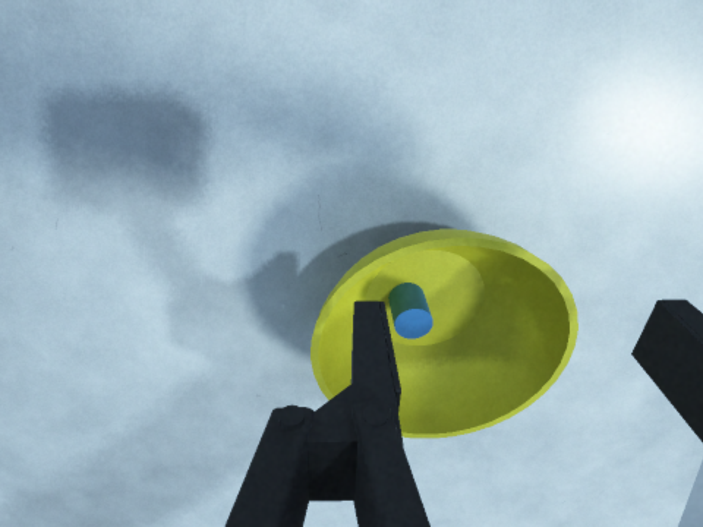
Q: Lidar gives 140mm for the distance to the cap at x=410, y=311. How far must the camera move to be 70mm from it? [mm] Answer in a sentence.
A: It works out to 70mm.
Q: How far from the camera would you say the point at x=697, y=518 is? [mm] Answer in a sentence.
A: In camera coordinates, the point at x=697, y=518 has a depth of 1434mm.
